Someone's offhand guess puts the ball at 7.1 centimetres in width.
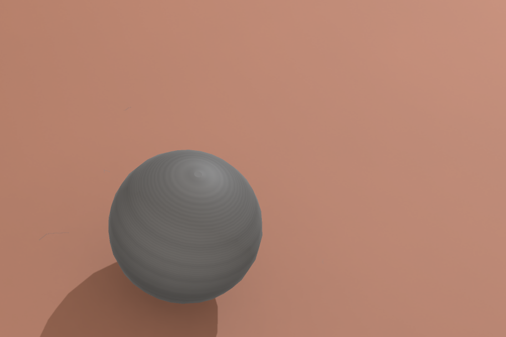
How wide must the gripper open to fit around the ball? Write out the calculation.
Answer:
Depth ≈ 92.3 cm
Opposite edges: (122, 183), (248, 270)
Size in the image = √((248 − 122)² + (270 − 183)²) = 153 px
Focal length ≈ 3350 px
Physical size = depth × size in the image / focal length = 92.3 × 153 / 3350 = 4.2 cm
